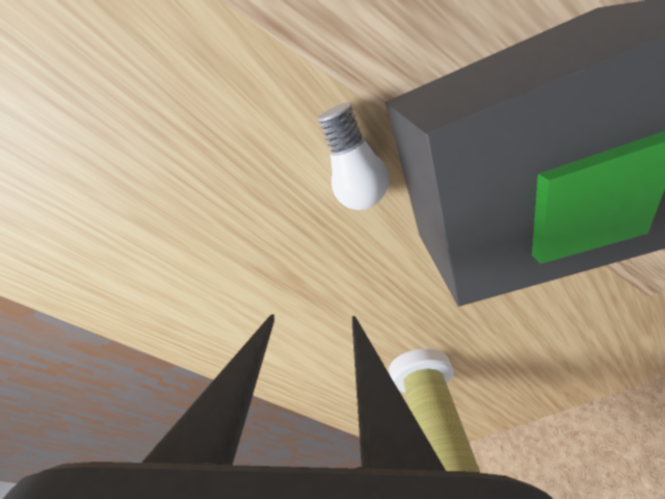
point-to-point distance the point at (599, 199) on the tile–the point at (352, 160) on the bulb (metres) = 0.136
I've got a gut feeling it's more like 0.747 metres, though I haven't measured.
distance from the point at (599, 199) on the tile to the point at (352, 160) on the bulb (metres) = 0.136
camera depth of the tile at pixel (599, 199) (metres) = 0.138
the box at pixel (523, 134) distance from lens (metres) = 0.125
